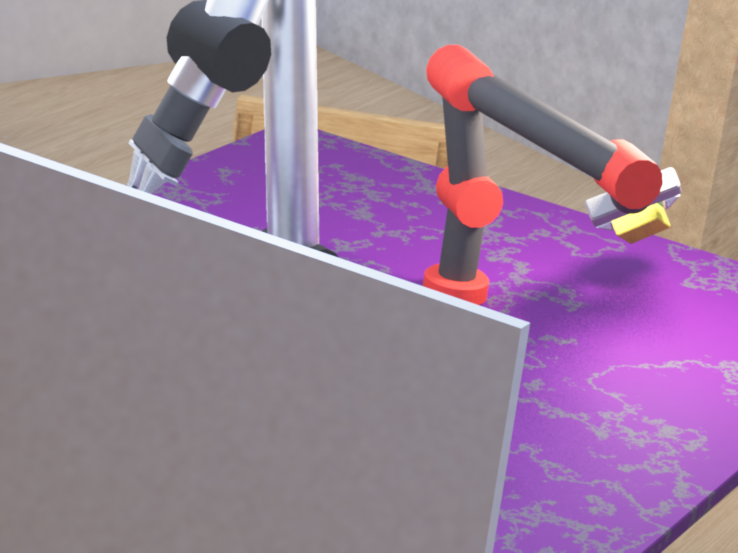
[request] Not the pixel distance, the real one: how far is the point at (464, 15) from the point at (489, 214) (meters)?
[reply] About 3.83 m
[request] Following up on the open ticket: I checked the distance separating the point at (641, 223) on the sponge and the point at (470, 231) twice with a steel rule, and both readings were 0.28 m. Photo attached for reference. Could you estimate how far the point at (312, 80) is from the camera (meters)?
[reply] About 3.33 m
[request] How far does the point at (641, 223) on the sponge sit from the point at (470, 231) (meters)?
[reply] 0.28 m
